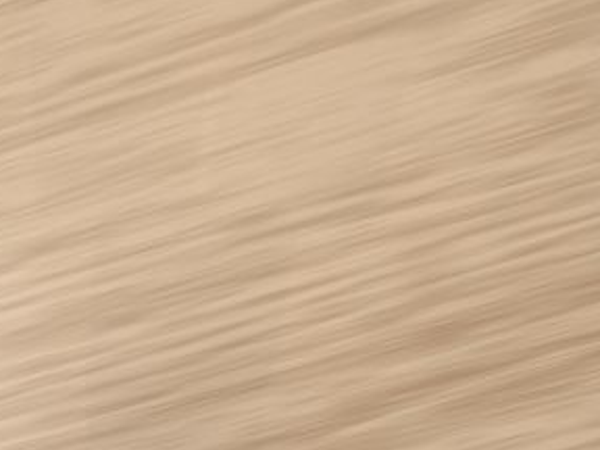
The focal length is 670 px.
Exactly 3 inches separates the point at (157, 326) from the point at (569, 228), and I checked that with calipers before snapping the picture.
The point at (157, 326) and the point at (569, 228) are 3 inches apart.
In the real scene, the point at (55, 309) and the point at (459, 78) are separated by 3 inches, point to point.
